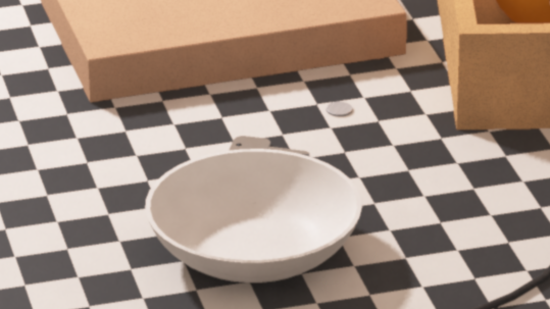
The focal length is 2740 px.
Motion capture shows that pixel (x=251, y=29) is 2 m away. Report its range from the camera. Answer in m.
2 m
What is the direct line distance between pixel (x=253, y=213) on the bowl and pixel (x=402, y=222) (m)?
0.1 m
